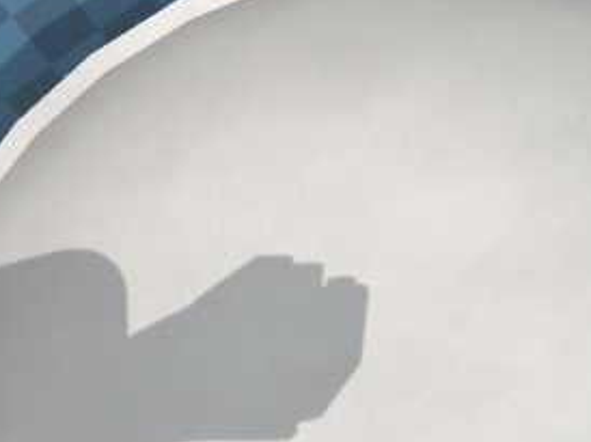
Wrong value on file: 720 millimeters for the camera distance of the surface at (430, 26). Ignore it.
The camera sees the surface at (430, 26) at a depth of 140 millimeters.
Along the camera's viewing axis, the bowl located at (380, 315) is 176 millimeters out.
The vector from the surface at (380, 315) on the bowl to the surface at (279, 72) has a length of 57 millimeters.
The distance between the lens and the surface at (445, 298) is 176 millimeters.
